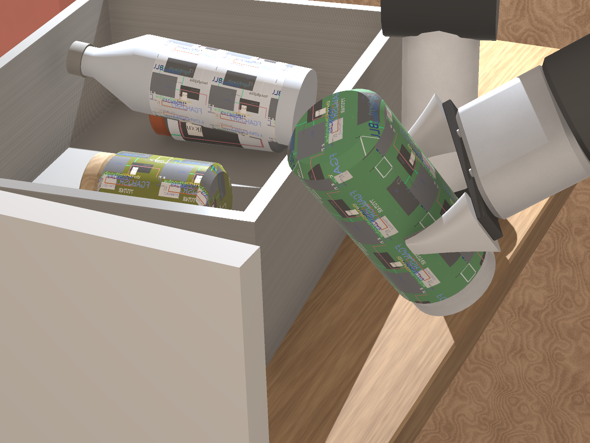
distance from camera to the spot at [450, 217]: 76.3 cm
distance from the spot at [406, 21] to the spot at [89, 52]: 31 cm
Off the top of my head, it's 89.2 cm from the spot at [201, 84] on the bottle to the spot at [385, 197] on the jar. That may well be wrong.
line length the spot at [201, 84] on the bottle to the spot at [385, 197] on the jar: 42.8 cm
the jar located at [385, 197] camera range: 76.2 cm
